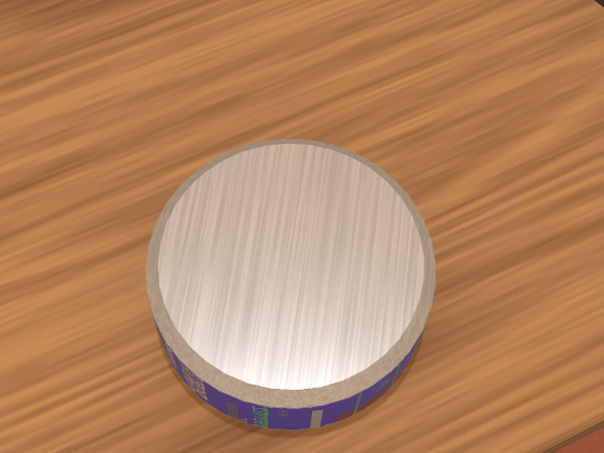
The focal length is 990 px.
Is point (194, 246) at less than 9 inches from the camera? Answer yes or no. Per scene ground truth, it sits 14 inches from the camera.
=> no
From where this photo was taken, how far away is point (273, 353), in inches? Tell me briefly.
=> 13 inches.
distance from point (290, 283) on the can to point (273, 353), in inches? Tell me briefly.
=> 1 inch
